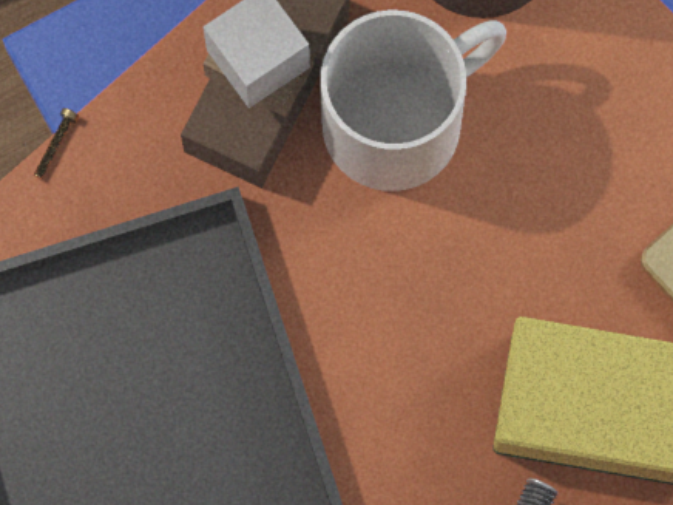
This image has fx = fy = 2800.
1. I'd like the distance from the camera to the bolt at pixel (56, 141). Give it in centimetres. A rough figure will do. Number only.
164
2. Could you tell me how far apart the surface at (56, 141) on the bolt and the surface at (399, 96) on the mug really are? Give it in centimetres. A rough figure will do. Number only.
20
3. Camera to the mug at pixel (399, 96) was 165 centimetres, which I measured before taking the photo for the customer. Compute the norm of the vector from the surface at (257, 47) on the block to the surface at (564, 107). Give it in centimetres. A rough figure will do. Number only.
21
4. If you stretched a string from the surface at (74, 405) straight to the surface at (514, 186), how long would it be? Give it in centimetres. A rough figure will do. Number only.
29
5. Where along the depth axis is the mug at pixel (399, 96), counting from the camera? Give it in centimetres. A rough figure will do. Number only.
165
